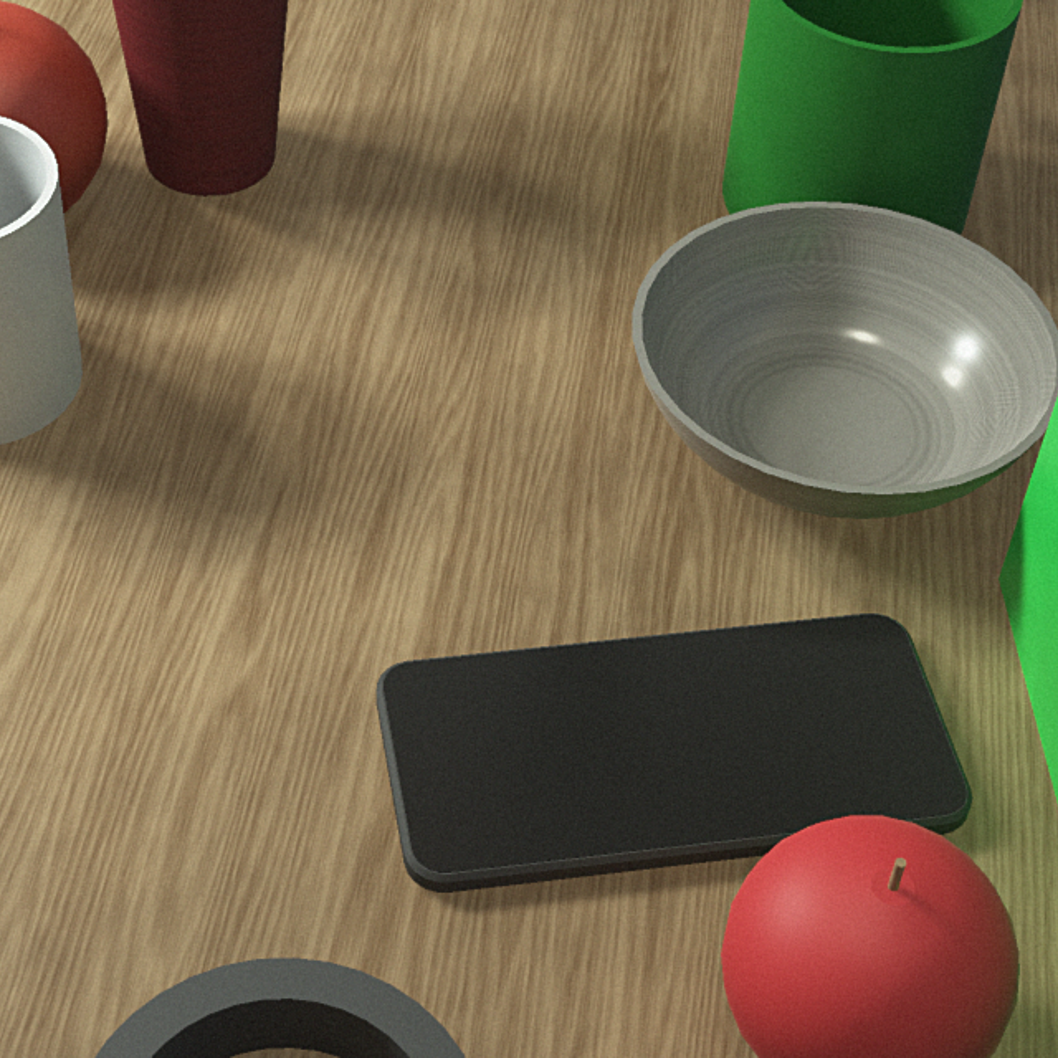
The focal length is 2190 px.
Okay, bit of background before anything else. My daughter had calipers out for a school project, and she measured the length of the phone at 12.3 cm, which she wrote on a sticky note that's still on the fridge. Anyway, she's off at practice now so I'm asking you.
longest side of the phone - 12.3 cm
